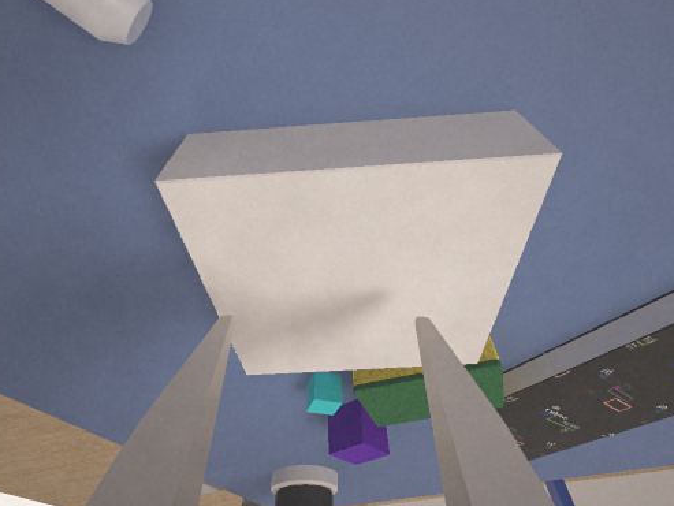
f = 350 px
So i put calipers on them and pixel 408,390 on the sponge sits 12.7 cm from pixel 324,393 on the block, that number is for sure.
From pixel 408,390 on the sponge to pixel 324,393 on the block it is 12.7 cm.
